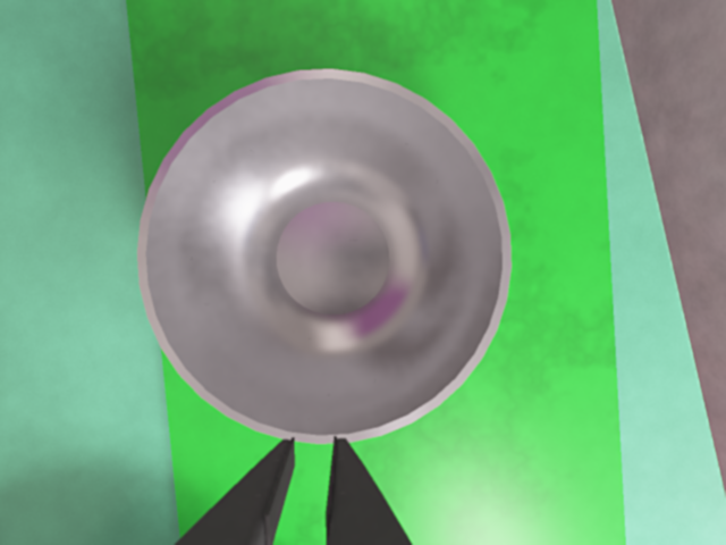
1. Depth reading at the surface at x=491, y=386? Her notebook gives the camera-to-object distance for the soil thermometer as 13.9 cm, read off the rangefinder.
19.6 cm
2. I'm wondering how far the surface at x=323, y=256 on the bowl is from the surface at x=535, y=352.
10.6 cm
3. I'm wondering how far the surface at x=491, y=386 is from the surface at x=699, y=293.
66.8 cm
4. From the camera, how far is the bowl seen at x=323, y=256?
18.9 cm
